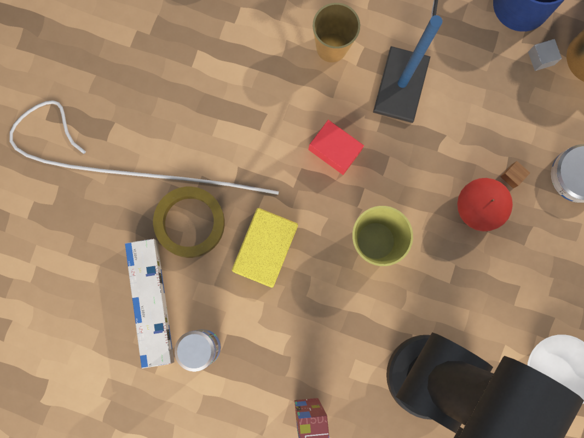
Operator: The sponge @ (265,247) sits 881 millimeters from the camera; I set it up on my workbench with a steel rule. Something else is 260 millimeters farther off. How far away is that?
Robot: 1141 millimeters
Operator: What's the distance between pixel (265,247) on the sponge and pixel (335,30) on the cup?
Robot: 272 millimeters
